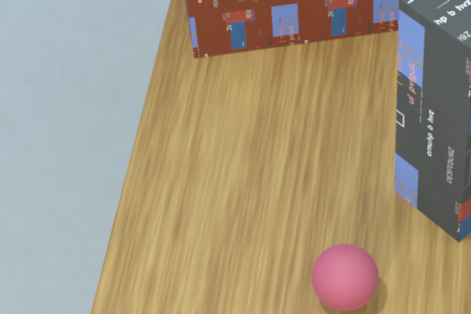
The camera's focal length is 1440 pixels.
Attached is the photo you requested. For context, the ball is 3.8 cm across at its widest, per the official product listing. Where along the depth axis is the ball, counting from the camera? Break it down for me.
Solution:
Actual span ≈ 3.8 cm (your figure)
Opposite edges: (311, 277), (378, 277)
Span in the image = 378 − 311 = 67 px
Depth = focal length × actual span ÷ span in the image = 1440 × 3.8 ÷ 67 = 81.7 cm
